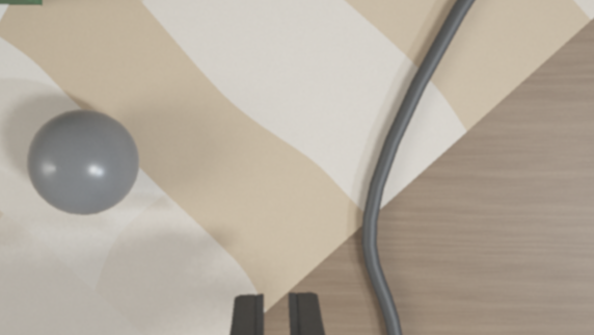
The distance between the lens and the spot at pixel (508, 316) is 21 cm.
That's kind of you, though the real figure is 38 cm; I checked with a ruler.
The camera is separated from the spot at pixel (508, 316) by 38 cm.
